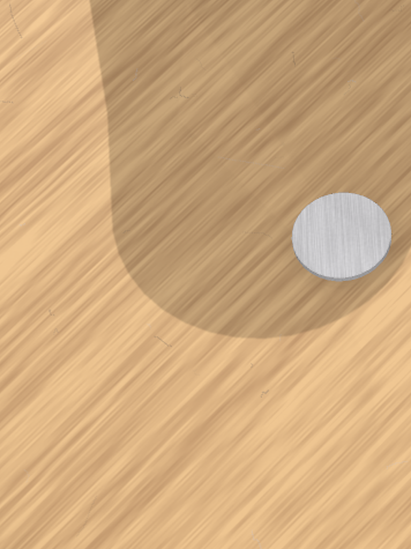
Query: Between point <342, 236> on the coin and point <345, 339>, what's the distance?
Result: 28 millimetres.
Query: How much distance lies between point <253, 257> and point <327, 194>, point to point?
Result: 25 millimetres.
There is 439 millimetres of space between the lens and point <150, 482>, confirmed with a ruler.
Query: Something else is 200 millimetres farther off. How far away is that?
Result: 639 millimetres.
